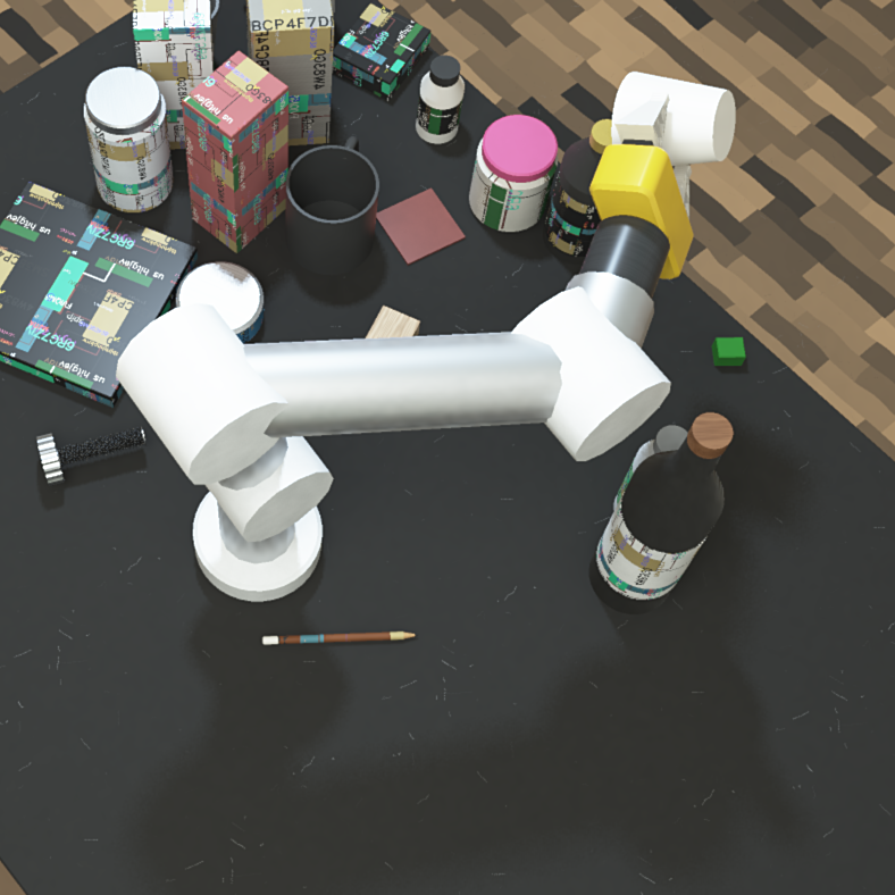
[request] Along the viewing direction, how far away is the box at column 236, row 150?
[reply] Estimated at 1.43 meters.
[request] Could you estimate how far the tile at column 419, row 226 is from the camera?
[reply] 1.59 meters from the camera.
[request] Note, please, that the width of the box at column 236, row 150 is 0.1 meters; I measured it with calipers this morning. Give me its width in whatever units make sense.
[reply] Using the given value, 0.1 meters.
